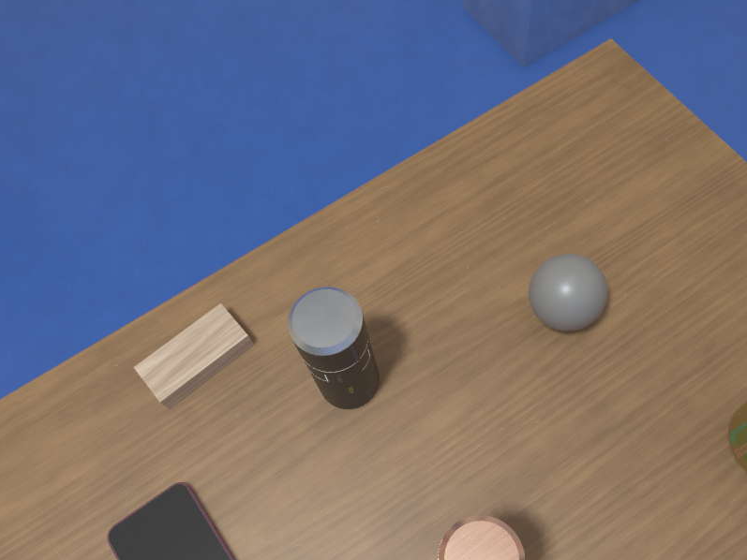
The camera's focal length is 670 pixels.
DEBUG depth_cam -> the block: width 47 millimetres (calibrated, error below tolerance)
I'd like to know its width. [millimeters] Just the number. 47
